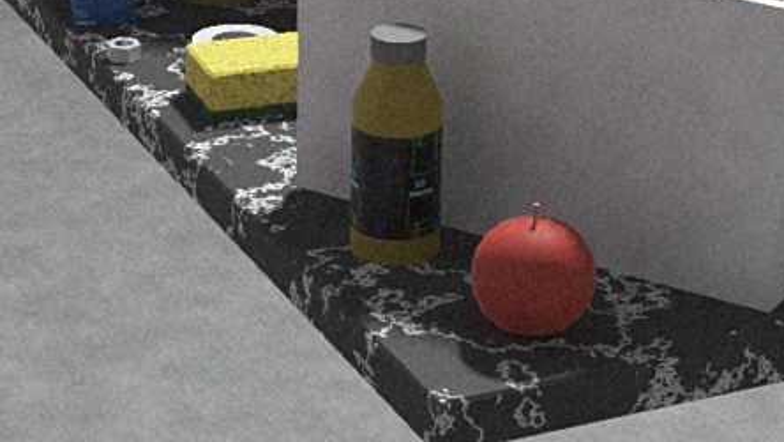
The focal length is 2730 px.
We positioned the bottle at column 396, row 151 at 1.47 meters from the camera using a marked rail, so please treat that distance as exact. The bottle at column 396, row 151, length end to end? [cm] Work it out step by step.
Depth: about 147.0 cm (your figure)
Endpoints: (395, 264), (398, 24)
Size in the image = sqrt((398 - 395)^2 + (264 - 24)^2) = 240 px
Actual size = depth * size in the image / focal length = 147.0 * 240 / 2730 = 12.9 cm
